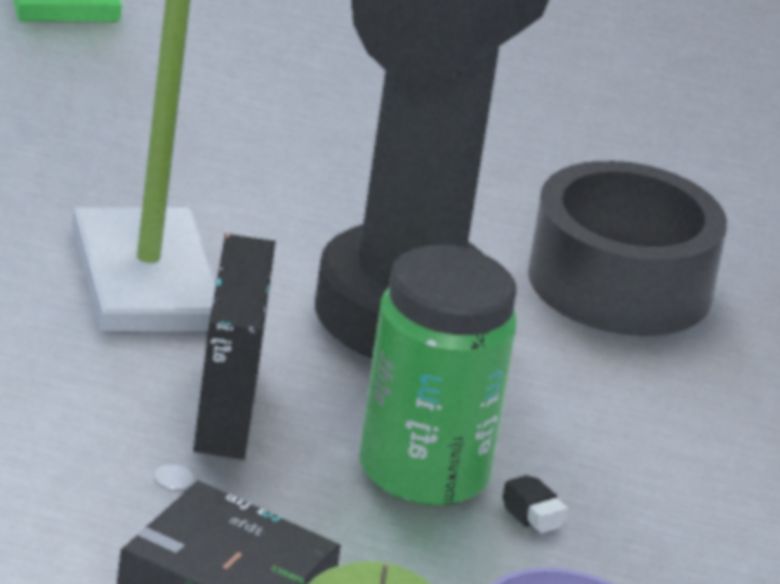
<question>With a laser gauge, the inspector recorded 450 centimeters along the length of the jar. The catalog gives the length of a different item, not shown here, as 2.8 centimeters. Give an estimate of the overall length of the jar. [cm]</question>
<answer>That 450 centimeters doesn't fit this picture. I'd estimate 13 centimeters.</answer>
